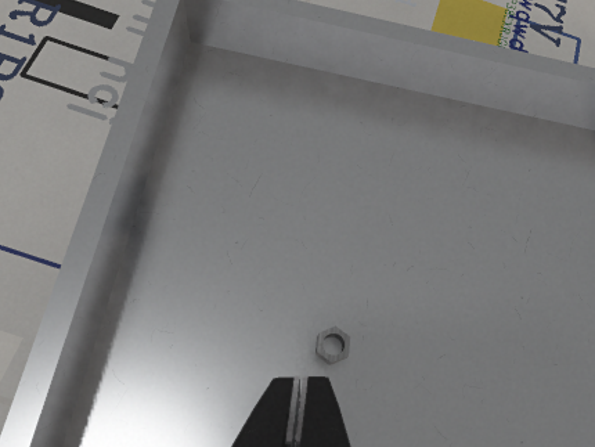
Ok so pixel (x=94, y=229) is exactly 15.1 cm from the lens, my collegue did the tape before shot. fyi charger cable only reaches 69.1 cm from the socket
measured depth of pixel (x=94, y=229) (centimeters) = 15.1
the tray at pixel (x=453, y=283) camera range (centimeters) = 17.7
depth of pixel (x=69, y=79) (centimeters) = 20
